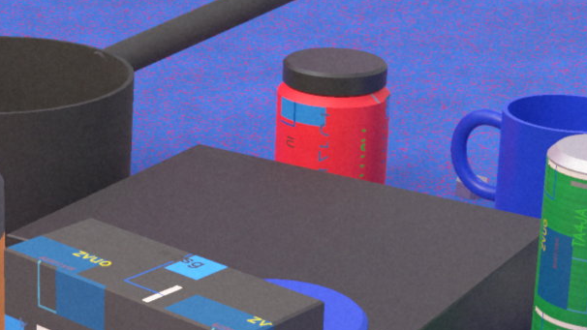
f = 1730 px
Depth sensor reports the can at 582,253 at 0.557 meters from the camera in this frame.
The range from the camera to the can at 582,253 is 0.557 meters.
